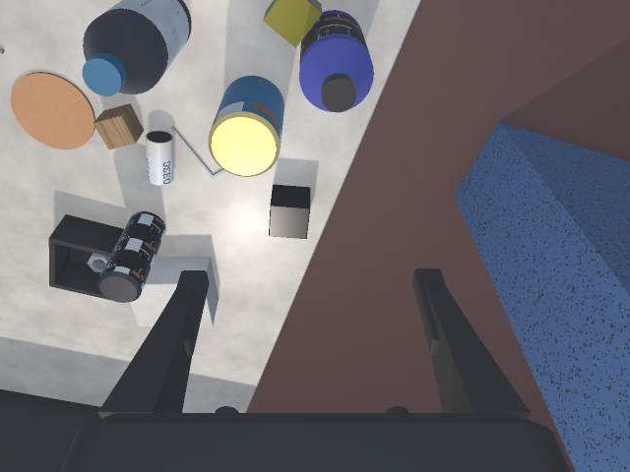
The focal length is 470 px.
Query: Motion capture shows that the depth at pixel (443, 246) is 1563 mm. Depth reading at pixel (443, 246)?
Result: It's 1563 mm away.
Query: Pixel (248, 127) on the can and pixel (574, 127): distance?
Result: Straight line: 1210 mm.
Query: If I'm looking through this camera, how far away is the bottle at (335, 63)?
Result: Depth: 345 mm.
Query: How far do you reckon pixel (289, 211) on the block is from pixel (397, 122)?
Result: I get 871 mm.
